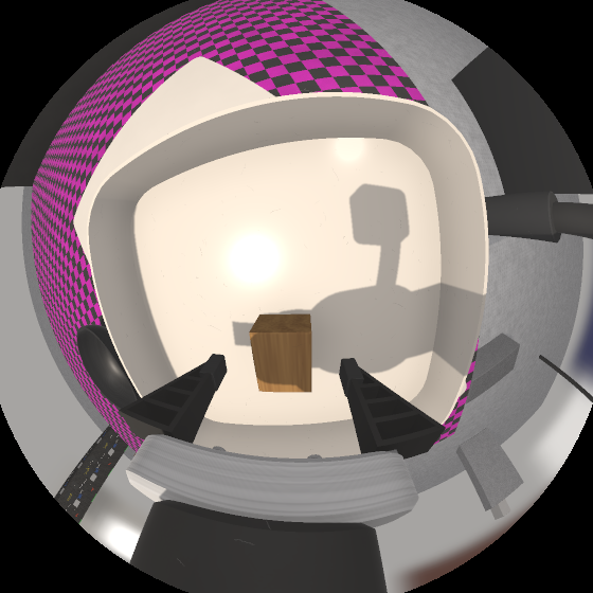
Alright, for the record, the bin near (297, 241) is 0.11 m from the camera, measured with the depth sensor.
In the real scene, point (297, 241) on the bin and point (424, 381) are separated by 0.16 m, point to point.
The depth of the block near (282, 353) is 0.1 m.
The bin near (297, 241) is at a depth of 0.11 m.
